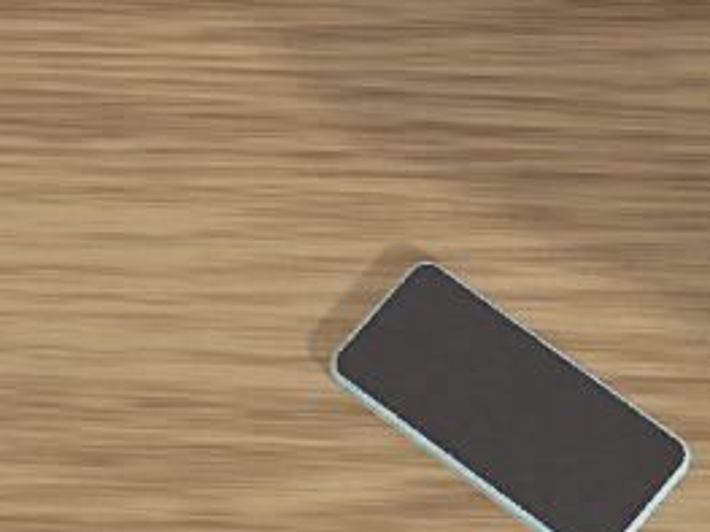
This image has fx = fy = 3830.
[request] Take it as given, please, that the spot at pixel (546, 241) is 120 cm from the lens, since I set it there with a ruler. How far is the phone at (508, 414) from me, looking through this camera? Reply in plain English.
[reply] The camera is 117 cm from the phone at (508, 414).
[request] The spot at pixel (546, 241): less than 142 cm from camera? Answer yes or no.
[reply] yes
